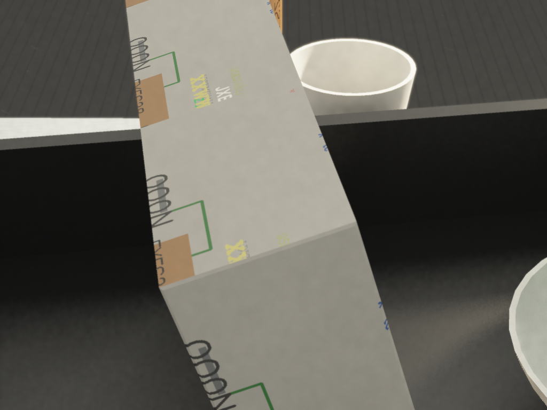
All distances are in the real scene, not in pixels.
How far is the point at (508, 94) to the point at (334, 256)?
95.2 inches
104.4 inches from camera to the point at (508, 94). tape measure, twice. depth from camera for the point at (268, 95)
14.7 inches
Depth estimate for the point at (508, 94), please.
104.4 inches
